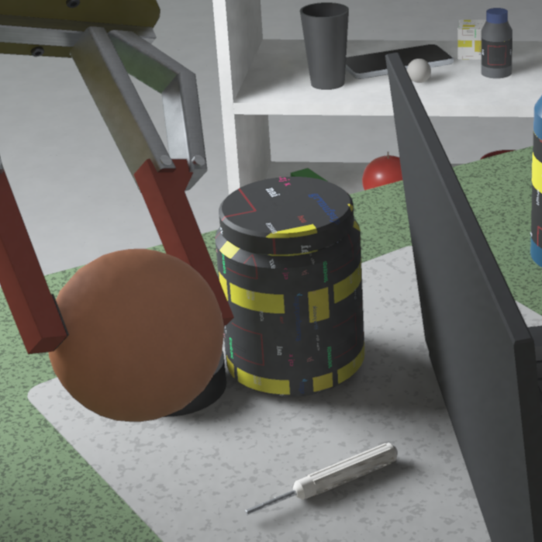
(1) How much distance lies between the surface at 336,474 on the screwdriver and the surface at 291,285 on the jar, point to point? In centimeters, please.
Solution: Roughly 11.4 centimetres in a straight line.
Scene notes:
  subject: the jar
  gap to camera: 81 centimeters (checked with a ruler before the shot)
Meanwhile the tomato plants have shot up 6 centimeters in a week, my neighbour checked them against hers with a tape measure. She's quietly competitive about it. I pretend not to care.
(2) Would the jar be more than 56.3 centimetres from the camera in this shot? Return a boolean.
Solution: true
